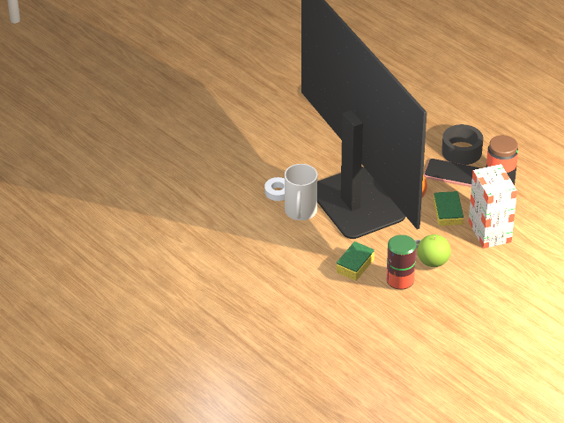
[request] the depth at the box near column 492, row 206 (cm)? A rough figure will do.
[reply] 419
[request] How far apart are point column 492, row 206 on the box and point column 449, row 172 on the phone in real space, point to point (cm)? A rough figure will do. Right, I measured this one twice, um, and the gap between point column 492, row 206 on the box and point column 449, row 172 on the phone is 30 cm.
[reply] 30
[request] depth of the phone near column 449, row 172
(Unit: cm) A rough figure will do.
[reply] 447
